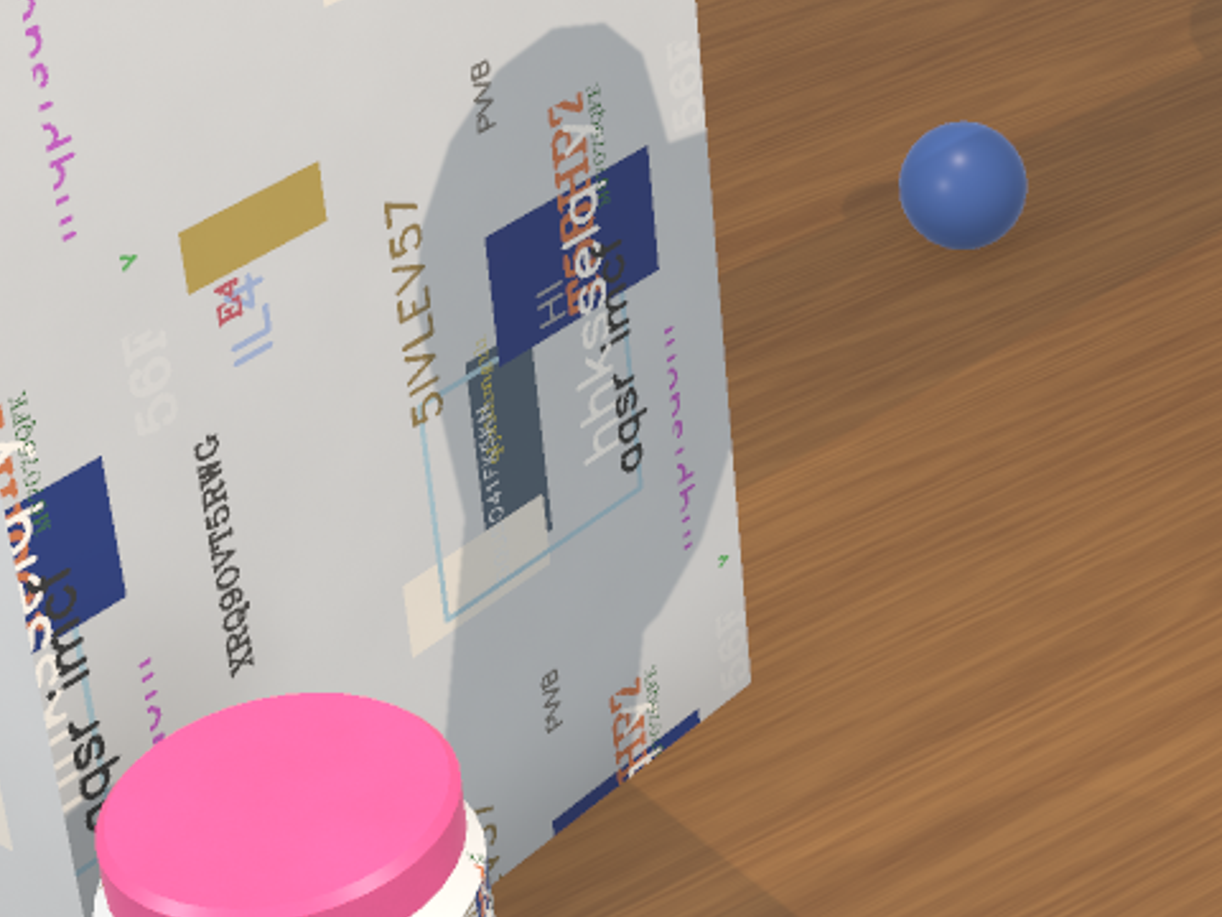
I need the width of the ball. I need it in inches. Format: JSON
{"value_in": 1.6}

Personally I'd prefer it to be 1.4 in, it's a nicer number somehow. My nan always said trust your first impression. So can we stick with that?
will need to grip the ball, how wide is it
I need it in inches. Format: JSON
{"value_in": 1.6}

